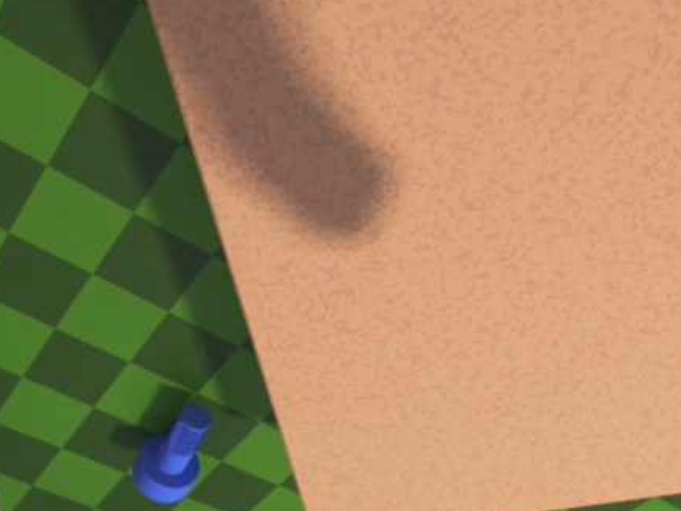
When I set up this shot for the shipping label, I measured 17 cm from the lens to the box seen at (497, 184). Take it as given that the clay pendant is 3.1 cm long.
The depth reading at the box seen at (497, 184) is 17 cm.
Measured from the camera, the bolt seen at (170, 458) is 27.1 cm away.
